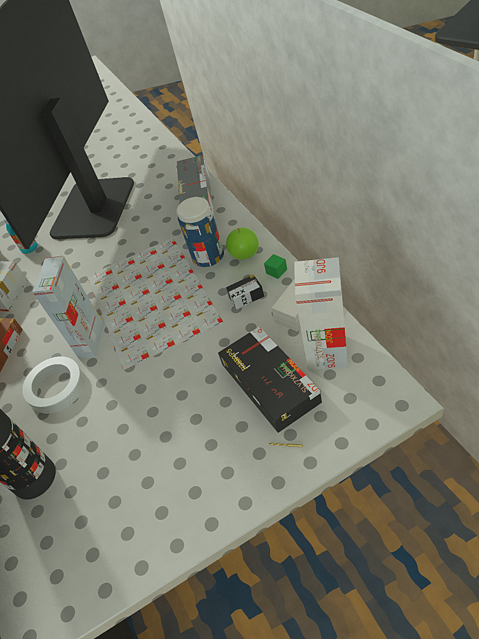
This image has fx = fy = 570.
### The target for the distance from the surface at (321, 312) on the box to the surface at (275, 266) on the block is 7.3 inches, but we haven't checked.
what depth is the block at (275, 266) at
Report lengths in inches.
43.9

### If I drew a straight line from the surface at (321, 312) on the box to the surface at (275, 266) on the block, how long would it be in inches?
10.9

